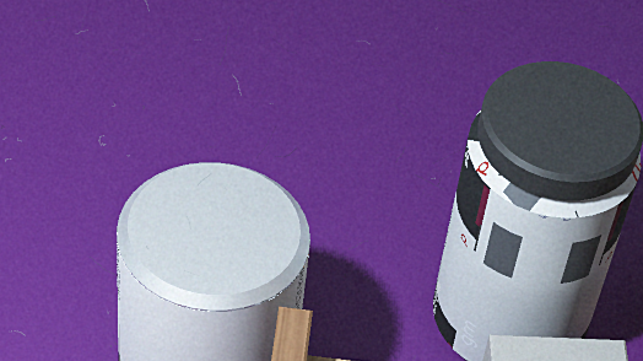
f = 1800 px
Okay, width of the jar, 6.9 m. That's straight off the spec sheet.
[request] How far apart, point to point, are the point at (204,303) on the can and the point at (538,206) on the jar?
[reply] Approx. 13.9 centimeters
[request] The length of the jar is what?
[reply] Approx. 11.8 centimeters
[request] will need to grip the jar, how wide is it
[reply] 6.9 m can't be right. It looks like about 6.9 centimeters.
